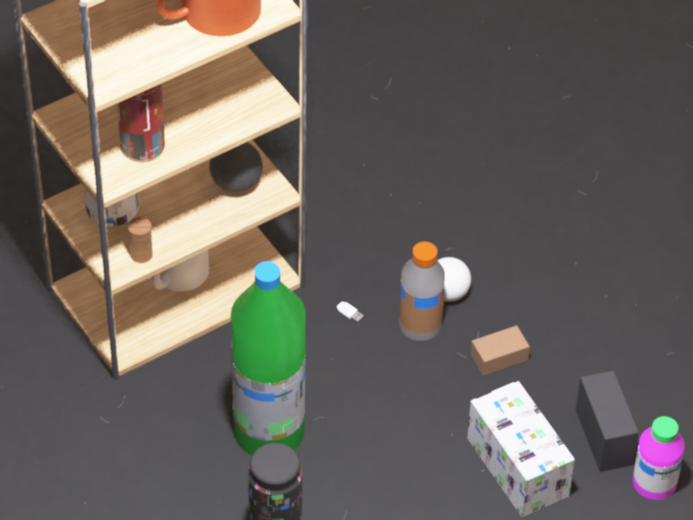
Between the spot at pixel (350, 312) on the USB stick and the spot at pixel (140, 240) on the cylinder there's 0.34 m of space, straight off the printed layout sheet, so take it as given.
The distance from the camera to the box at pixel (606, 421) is 3.13 m.
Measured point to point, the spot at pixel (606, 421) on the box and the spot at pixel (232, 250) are 0.57 m apart.
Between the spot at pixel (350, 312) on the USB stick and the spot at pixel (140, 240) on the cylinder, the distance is 0.34 m.
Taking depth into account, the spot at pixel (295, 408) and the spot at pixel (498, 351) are 0.3 m apart.
